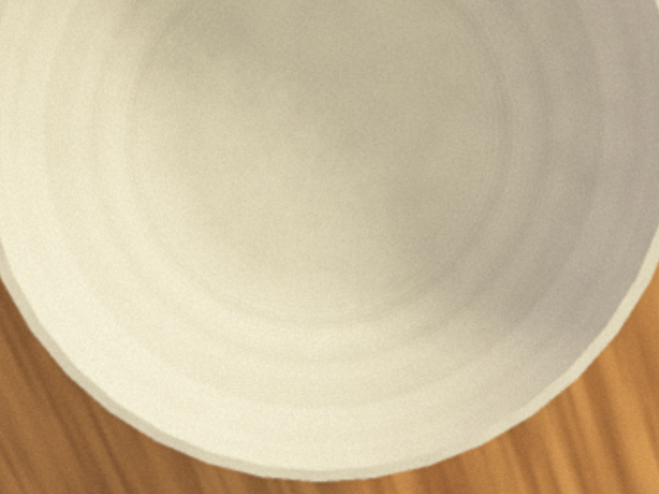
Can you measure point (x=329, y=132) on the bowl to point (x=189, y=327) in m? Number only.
0.061
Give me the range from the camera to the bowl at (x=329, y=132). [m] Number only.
0.191
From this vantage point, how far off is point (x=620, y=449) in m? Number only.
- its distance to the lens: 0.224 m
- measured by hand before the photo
0.224
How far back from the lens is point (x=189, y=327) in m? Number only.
0.193
